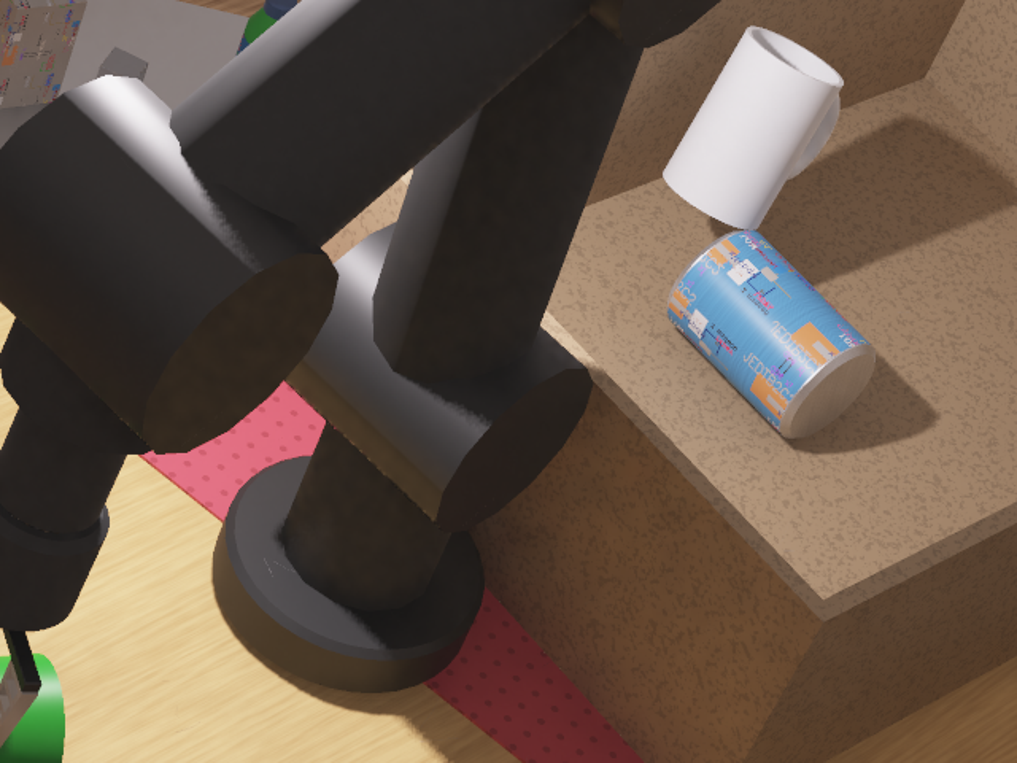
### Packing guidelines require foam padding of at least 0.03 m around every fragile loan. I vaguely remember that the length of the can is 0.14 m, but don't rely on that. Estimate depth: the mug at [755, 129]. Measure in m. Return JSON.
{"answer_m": 2.11}

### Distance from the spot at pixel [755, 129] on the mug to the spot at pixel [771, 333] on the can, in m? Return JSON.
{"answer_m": 0.12}

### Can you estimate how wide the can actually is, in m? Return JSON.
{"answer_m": 0.07}

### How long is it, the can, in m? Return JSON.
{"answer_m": 0.12}

